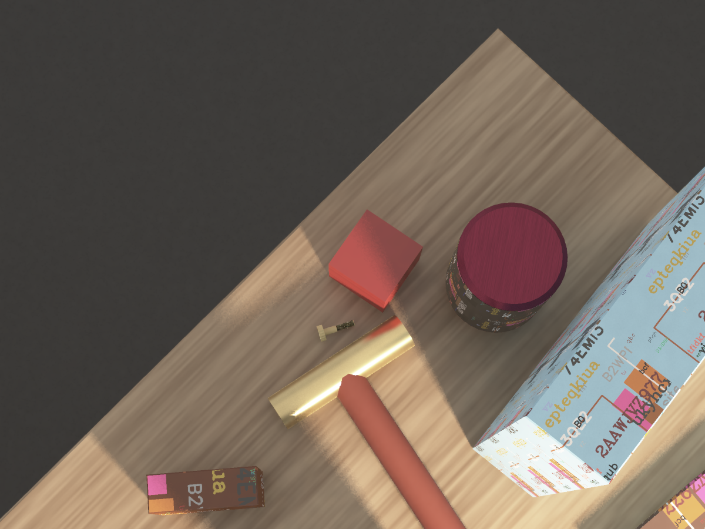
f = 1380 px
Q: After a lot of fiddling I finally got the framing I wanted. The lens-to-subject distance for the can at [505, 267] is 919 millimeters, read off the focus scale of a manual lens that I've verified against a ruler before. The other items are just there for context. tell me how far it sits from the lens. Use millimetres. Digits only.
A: 919
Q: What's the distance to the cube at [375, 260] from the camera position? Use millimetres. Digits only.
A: 982
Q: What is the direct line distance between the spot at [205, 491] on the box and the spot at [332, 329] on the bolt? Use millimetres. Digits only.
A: 163
